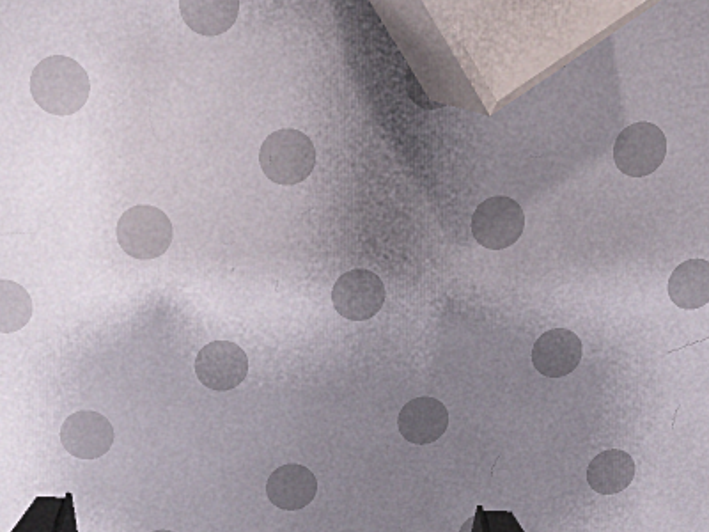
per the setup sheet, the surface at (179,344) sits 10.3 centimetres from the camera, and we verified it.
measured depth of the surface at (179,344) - 10.3 centimetres
